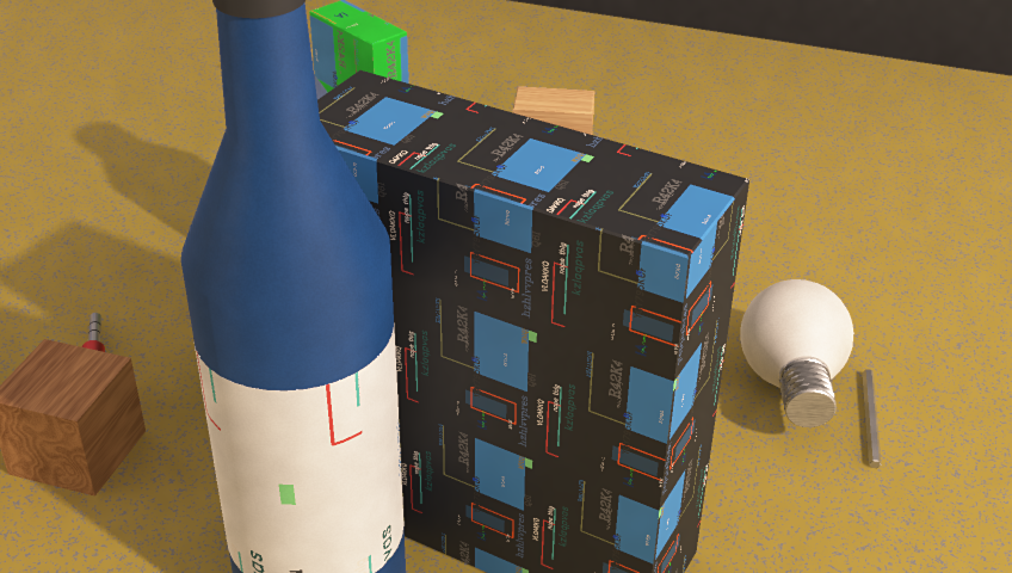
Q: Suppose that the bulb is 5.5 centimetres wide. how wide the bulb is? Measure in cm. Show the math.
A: True size = 5.5 cm (your figure)
There's nothing to calculate: the width is 5.5 cm.
